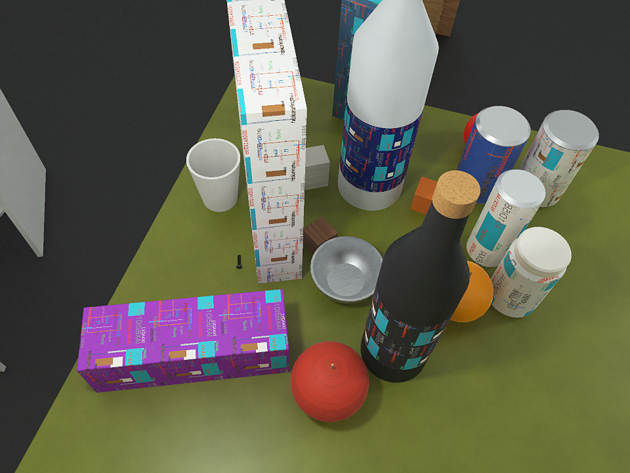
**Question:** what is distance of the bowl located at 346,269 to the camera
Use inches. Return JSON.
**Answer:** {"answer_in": 27.5}

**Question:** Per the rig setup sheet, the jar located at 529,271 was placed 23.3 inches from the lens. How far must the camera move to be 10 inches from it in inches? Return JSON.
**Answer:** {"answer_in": 13.3}

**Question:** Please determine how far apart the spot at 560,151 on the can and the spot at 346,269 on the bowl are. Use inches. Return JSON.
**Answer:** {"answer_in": 11.4}

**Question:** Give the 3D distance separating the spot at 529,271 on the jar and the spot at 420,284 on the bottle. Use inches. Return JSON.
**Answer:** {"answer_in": 7.6}

